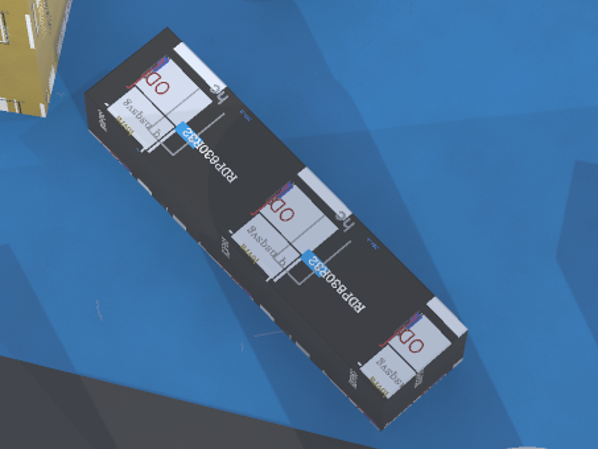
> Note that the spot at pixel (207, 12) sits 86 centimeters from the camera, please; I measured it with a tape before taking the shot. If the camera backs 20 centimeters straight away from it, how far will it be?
That comes to 106 centimeters.
